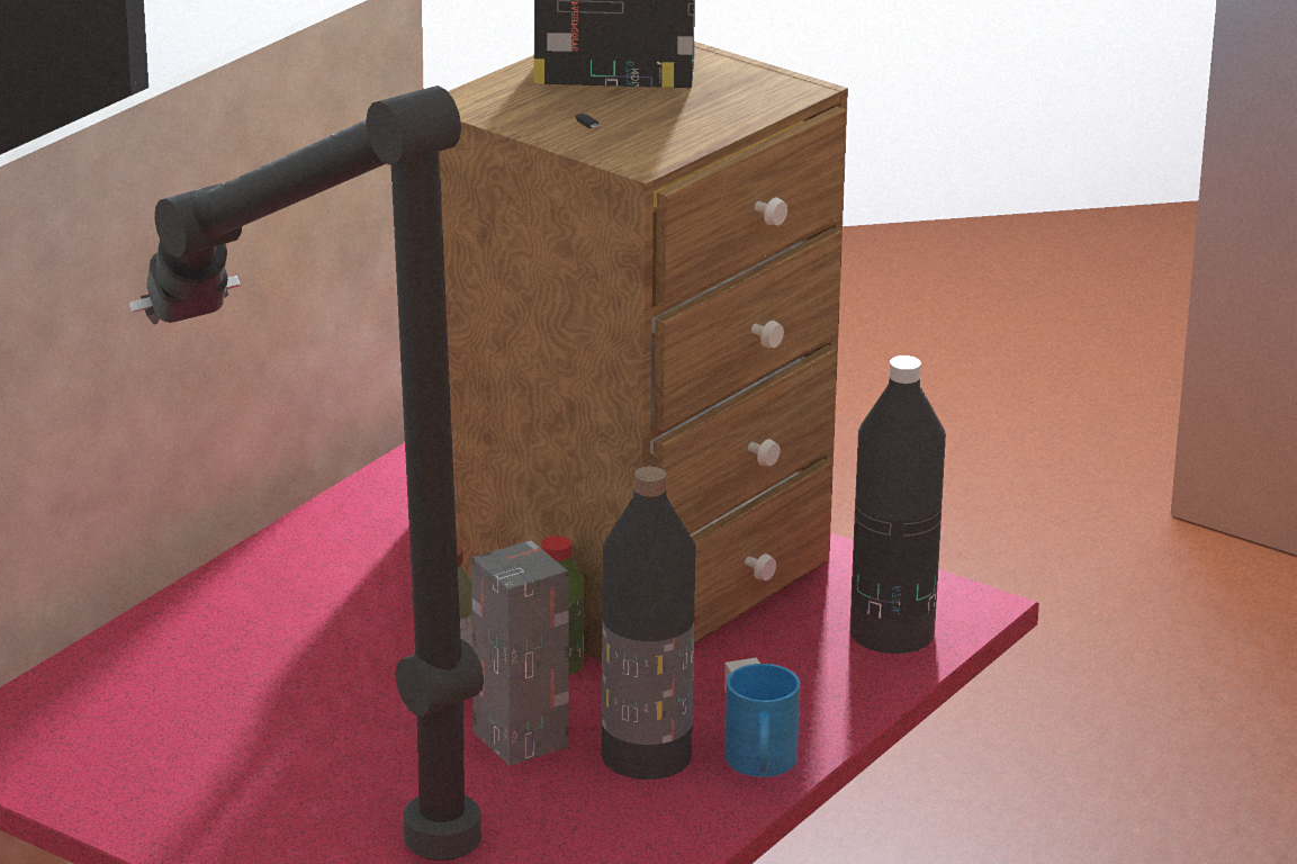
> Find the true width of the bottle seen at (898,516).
0.09 meters.
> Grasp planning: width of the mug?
0.07 meters.
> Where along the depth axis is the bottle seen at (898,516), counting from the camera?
3.57 meters.
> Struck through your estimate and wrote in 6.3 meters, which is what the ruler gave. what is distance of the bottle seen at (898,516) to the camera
6.3 meters.
